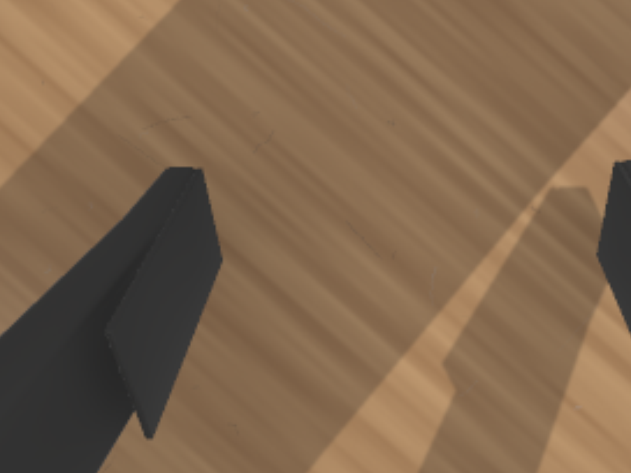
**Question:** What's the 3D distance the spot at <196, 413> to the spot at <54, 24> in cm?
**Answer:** 8.8 centimetres

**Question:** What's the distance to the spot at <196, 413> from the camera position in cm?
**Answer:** 13.8 centimetres

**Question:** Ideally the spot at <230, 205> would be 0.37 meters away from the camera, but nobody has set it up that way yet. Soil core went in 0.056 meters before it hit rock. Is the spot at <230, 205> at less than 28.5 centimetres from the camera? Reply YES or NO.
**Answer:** YES

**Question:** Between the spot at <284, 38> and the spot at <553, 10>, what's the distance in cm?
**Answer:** 5.8 centimetres

